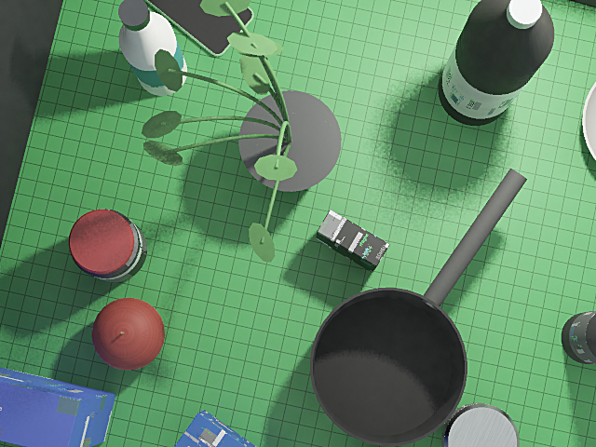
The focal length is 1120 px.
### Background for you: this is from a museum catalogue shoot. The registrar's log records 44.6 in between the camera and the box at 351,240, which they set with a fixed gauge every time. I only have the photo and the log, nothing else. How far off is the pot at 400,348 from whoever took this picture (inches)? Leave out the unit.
46.9

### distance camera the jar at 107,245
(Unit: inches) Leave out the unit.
44

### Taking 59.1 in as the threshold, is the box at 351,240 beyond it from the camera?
No.

